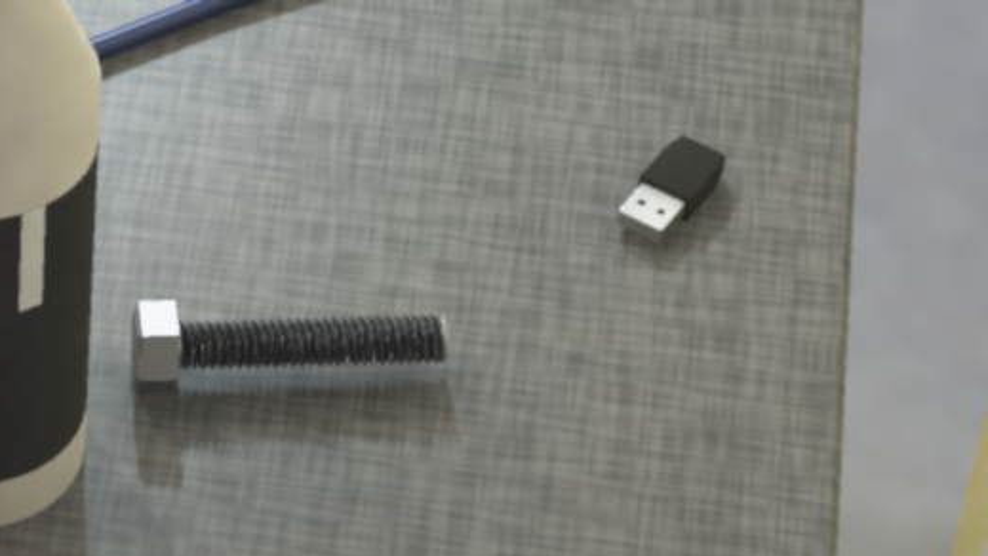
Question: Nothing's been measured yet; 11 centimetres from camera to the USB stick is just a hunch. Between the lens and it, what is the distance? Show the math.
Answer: Physical span ≈ 1.5 cm
Opposite edges: (648, 169), (695, 210)
Apparent span = √((695 − 648)² + (210 − 169)²) = 62 px
Focal length ≈ 4660 px
Depth = focal length × physical span / apparent span = 4660 × 1.5 / 62 = 112.7 cm
